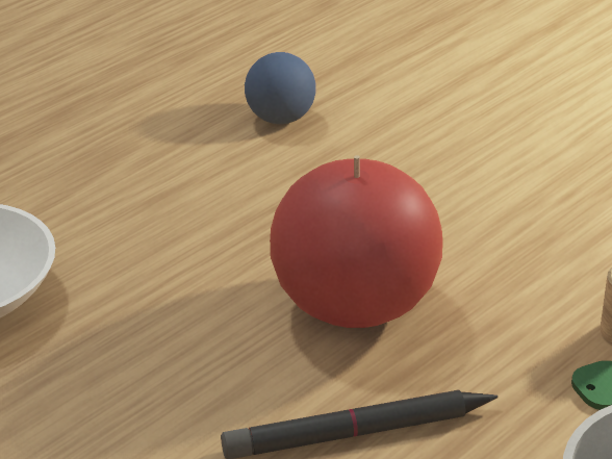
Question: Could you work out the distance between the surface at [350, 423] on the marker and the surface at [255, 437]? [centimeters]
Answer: 4 centimetres.

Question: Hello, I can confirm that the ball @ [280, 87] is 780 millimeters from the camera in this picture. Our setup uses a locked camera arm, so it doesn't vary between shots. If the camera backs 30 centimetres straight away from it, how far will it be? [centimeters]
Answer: 108 centimetres.

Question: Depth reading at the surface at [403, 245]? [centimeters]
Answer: 62 centimetres.

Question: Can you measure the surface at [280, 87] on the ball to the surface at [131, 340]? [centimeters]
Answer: 18.9 centimetres.

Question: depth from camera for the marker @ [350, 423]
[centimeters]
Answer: 59.6 centimetres.

